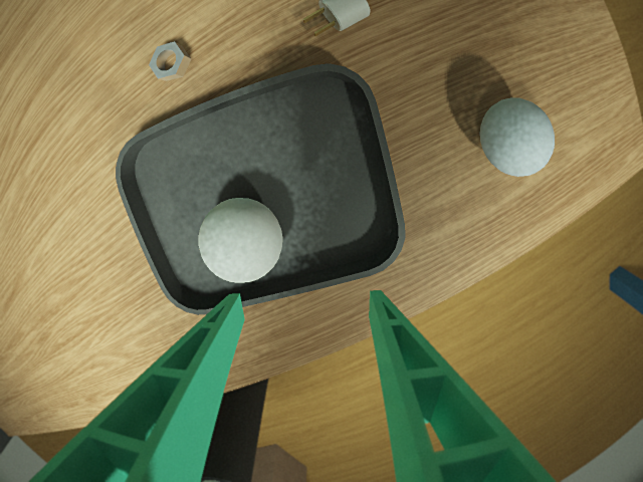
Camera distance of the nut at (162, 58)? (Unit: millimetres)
175
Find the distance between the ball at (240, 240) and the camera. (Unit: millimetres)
171
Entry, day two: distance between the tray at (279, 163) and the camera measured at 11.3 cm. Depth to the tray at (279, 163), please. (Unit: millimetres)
113
